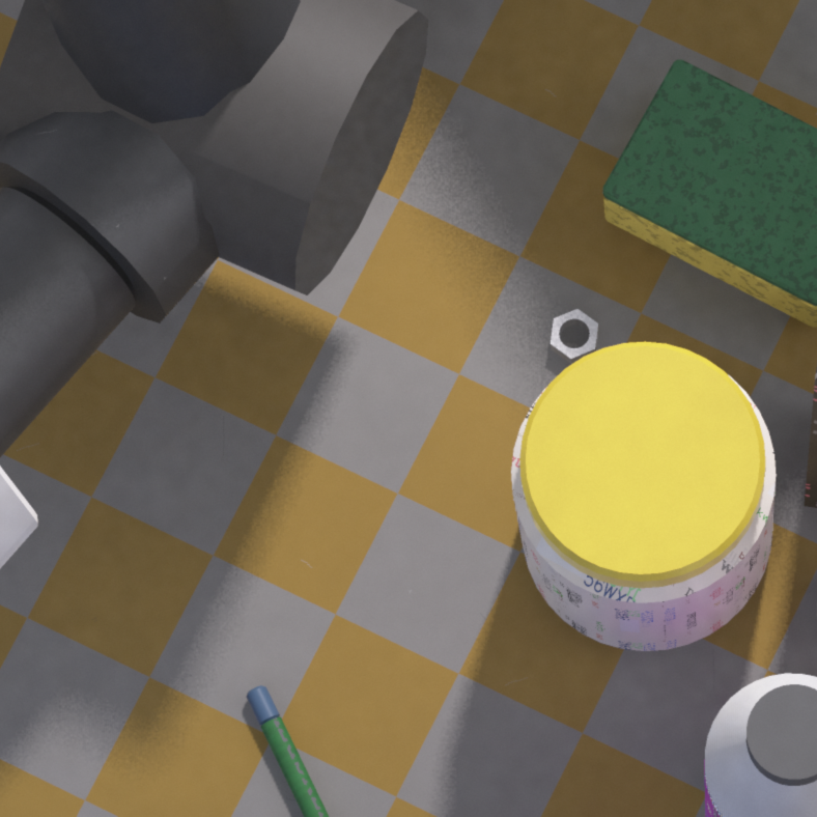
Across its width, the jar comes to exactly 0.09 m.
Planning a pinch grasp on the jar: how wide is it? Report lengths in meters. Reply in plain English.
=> 0.09 m
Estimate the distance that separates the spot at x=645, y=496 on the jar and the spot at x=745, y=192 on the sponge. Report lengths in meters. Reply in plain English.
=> I get 0.16 m.
